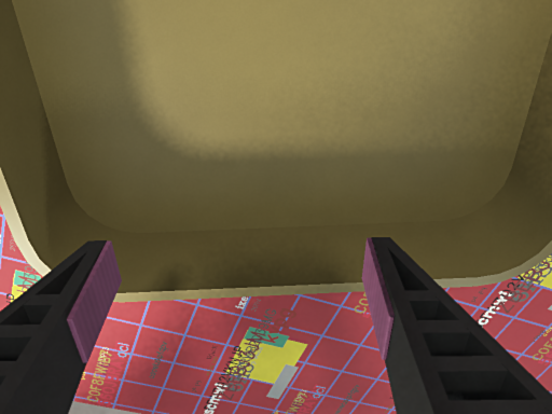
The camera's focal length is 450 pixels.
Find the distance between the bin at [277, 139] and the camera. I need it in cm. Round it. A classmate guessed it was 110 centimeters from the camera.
25 centimeters
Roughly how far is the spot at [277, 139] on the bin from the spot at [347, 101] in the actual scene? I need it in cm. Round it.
4 centimeters
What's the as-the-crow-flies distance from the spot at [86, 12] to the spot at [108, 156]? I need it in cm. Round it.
7 centimeters
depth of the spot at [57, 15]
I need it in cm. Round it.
21 centimeters
